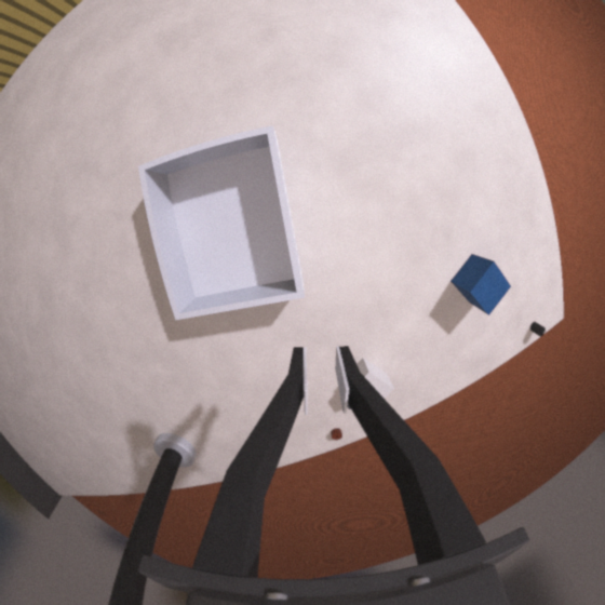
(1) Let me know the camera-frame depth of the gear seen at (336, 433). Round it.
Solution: 0.44 m
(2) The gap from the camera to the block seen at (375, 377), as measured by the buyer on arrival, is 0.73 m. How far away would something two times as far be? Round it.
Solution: 1.46 m
